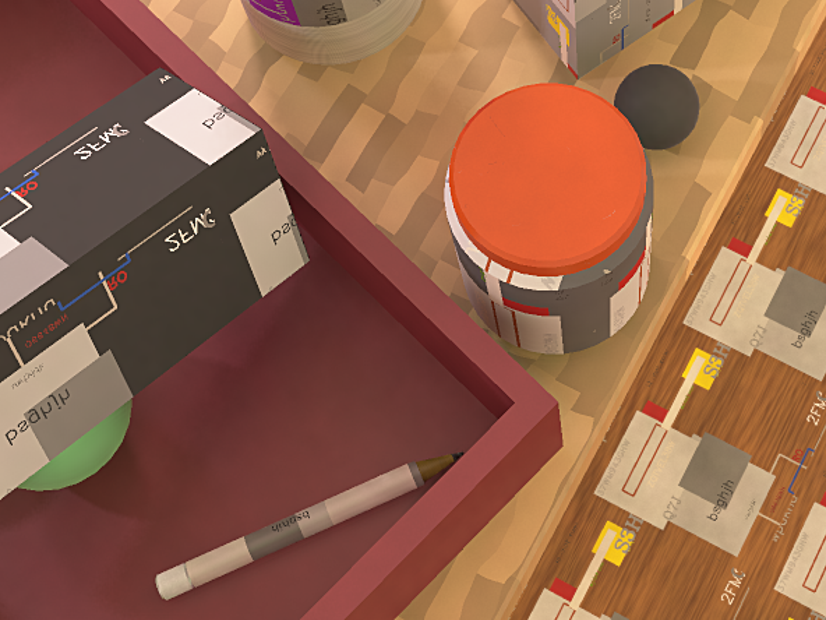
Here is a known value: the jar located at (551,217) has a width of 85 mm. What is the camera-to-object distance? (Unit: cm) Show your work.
Actual span: about 8.5 cm (your figure)
Edge pixels: (448, 219), (652, 219)
Span in pixels = 652 - 448 = 204 px
Focal length: about 1720 px
Depth = focal length * actual span / span in pixels = 1720 * 8.5 / 204 = 71.7 cm
